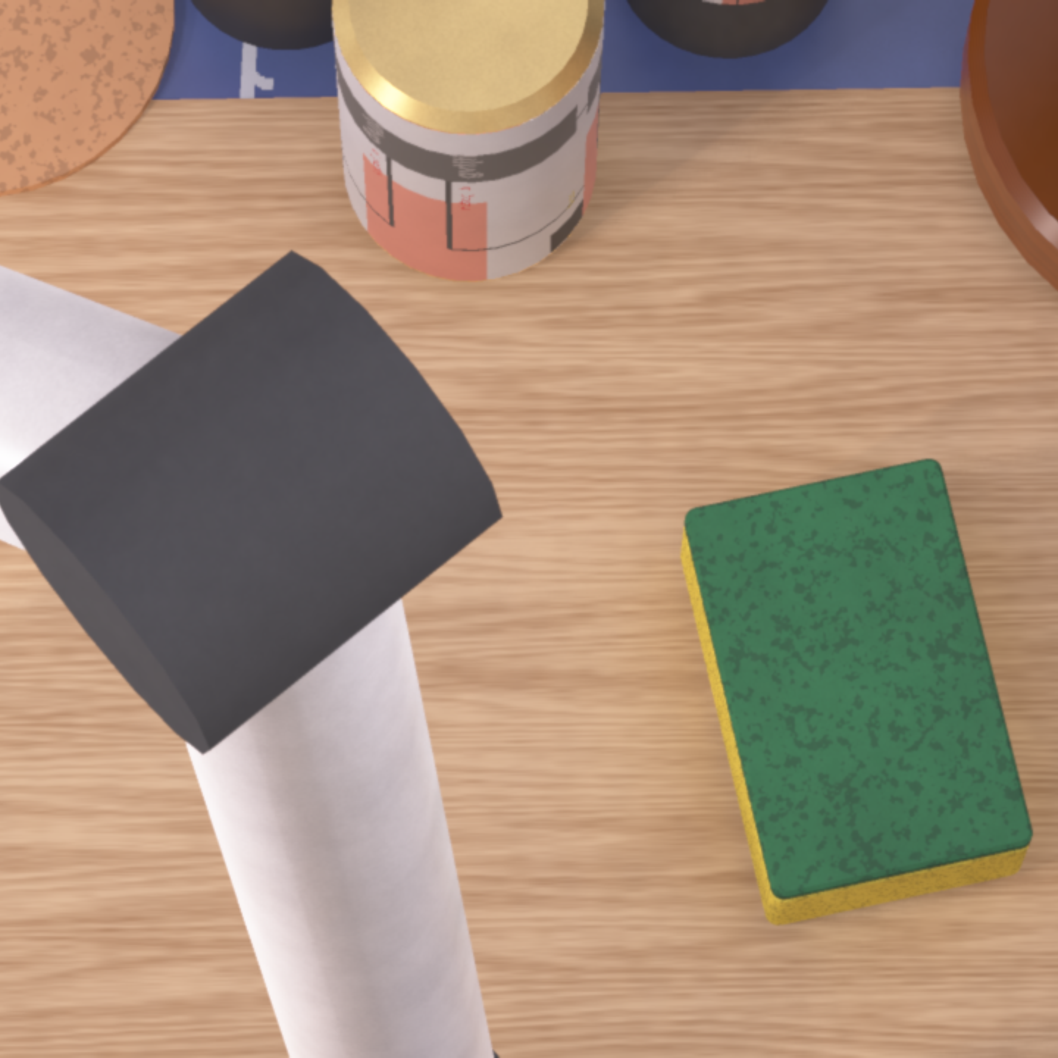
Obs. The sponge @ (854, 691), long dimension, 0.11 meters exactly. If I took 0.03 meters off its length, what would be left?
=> That comes to 0.08 meters.
